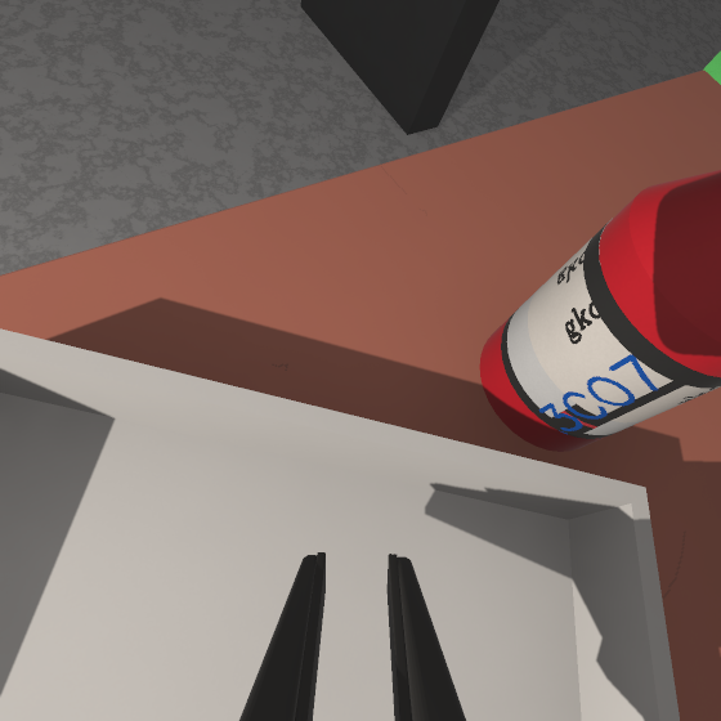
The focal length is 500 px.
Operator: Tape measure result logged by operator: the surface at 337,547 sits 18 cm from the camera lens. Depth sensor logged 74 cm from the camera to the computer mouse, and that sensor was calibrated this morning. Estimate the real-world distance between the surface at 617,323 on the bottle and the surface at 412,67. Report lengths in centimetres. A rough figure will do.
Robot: 220 cm.
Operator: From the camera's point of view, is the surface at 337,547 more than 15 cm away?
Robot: Yep.
